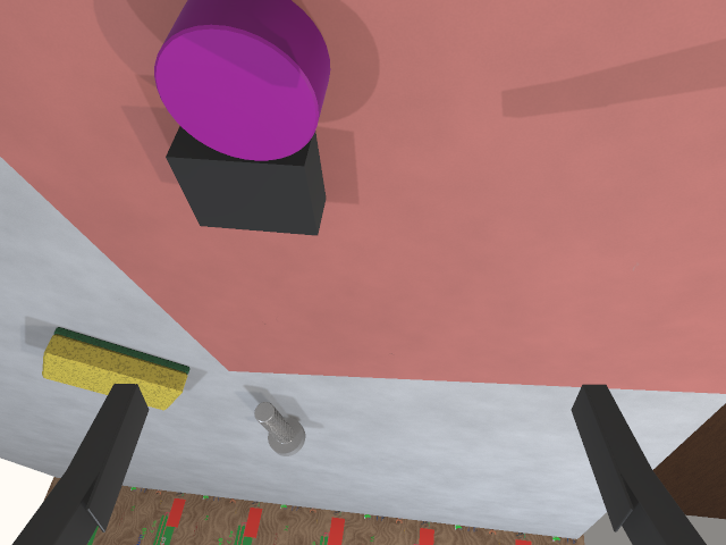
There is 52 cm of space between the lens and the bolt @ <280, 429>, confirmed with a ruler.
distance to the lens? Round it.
52 cm
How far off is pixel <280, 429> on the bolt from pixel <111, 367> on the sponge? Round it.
17 cm
